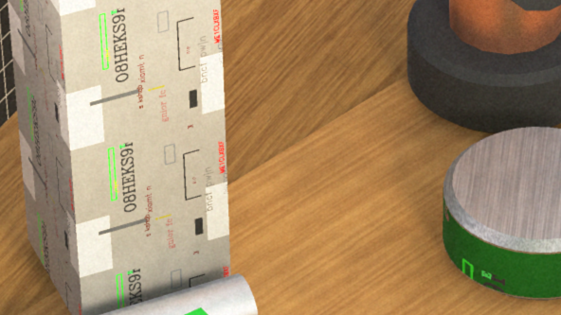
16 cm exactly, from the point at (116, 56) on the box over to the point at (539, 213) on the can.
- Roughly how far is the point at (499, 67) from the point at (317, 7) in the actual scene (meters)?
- Straight line: 0.1 m.
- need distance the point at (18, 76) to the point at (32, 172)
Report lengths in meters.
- 0.04 m
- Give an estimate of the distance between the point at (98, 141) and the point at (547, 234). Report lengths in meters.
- It comes to 0.15 m.
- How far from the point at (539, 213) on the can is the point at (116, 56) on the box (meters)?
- It's 0.16 m.
